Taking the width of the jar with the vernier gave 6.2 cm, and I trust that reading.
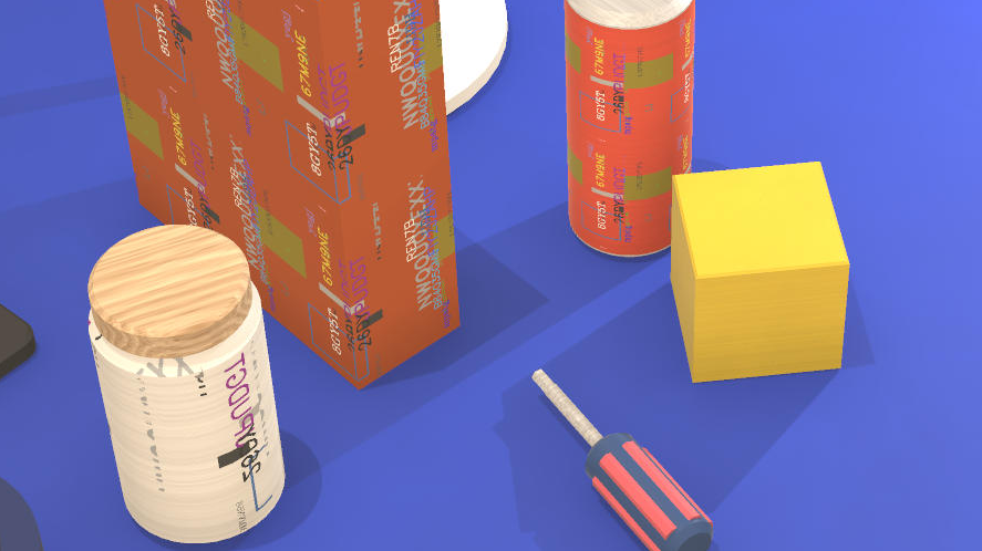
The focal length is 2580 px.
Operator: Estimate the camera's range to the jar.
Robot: 93 cm from the camera.
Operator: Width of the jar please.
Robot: It's 6.2 cm.
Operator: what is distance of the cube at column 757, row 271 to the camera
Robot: That's 101.2 cm.
